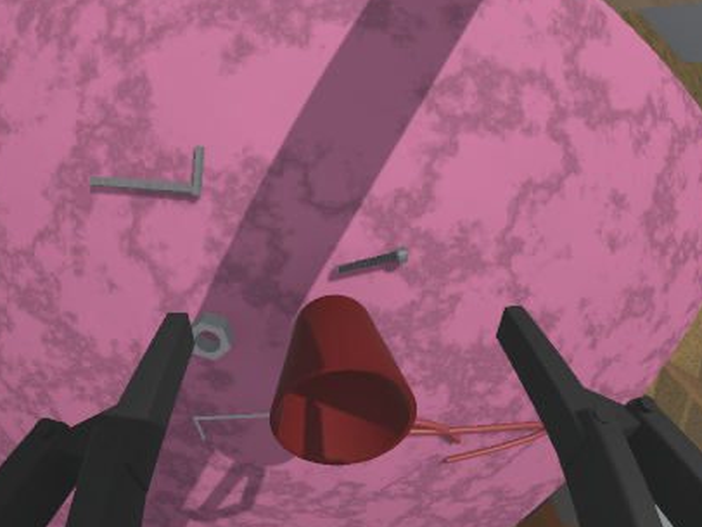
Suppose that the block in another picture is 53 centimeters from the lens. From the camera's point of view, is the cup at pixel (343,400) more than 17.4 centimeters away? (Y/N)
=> Y
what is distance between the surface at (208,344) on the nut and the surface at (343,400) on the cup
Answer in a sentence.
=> Measured point to point, the surface at (208,344) on the nut and the surface at (343,400) on the cup are 9.4 centimeters apart.
